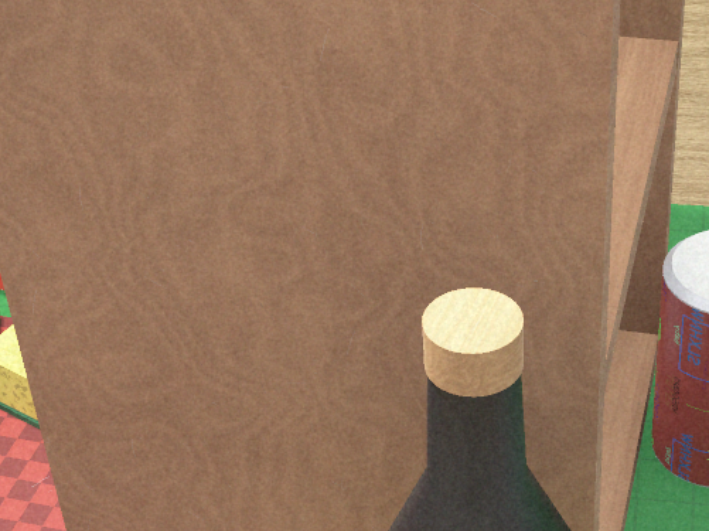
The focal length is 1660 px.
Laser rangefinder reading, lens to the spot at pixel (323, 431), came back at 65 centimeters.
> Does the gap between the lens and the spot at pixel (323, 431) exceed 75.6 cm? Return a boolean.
False
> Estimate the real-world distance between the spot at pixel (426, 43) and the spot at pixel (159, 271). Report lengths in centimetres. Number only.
15.2
